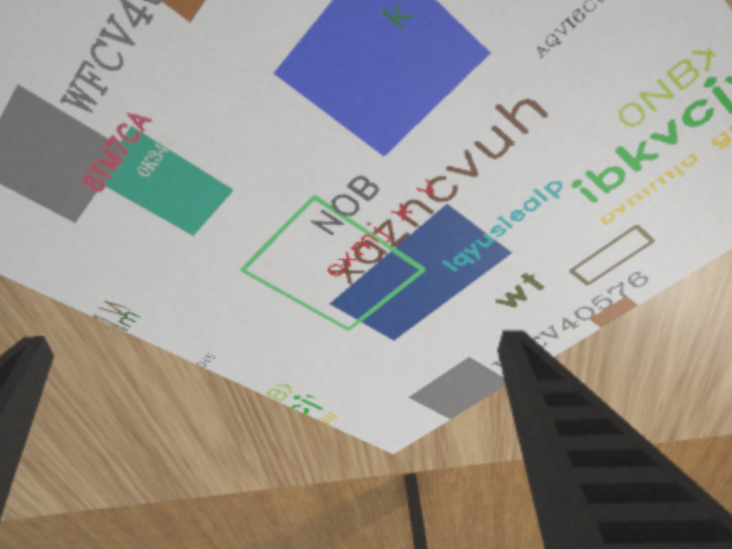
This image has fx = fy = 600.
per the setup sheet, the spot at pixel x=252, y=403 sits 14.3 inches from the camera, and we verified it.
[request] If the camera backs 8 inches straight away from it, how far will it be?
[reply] That would be 22.3 inches.
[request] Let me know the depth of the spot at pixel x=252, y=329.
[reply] It's 12.5 inches away.
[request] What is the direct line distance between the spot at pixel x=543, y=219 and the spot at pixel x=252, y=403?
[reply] I get 7.9 inches.
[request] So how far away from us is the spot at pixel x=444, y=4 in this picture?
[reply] The camera is 8.3 inches from the spot at pixel x=444, y=4.
